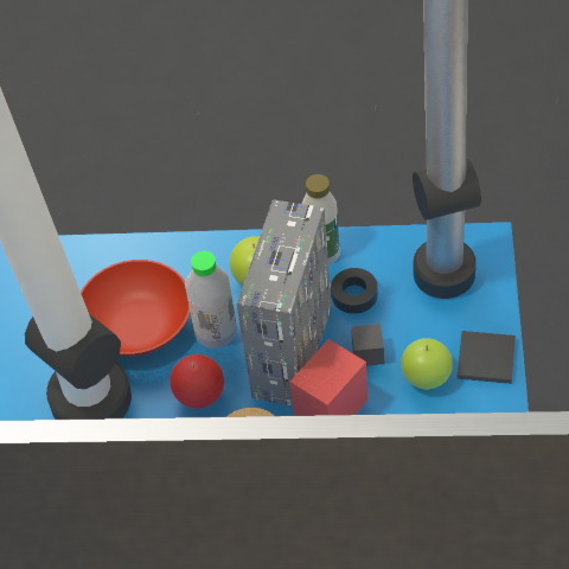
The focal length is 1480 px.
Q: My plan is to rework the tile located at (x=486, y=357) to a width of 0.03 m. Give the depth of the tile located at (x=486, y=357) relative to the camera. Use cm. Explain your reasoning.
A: Actual span ~ 6.6 cm
Opposite edges: (459, 354), (512, 359)
Span in the image = sqrt((512 - 459)**2 + (359 - 354)**2) = 53 px
Distance = focal length * actual span / span in the image = 1480 * 6.6 / 53 = 184.3 cm
